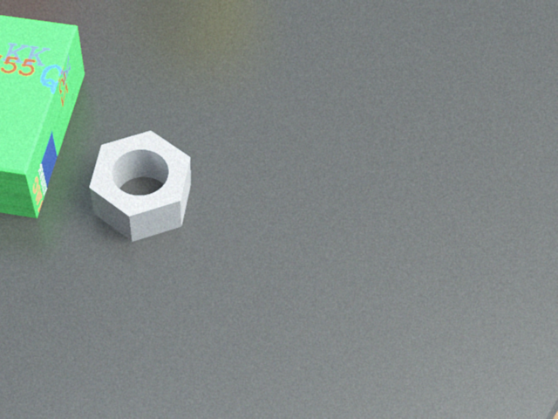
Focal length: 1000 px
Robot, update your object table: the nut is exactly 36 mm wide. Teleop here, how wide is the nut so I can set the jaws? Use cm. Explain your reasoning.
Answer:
Real size ~ 3.6 cm, as given
So the width is 3.6 cm.
